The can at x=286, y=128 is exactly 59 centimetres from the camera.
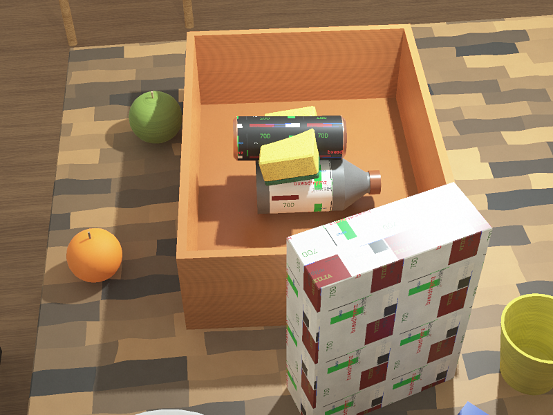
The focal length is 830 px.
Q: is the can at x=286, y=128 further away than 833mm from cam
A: No
